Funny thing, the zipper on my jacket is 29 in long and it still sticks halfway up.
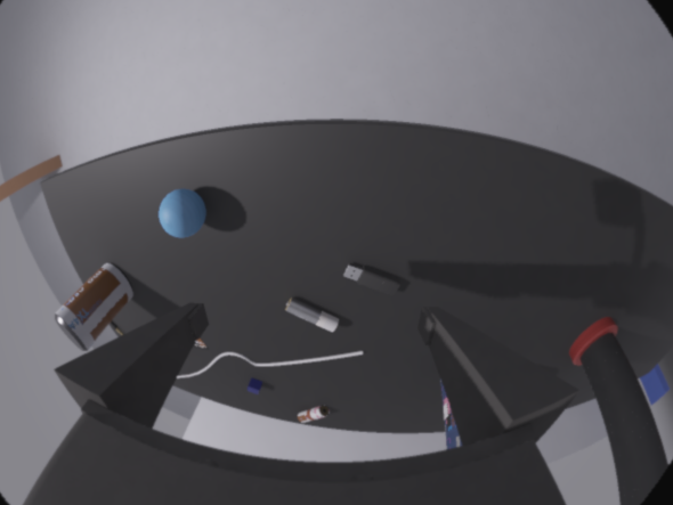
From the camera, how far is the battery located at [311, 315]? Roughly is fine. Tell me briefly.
9 in.
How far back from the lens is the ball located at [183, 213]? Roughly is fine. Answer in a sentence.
The camera is 6 in from the ball located at [183, 213].
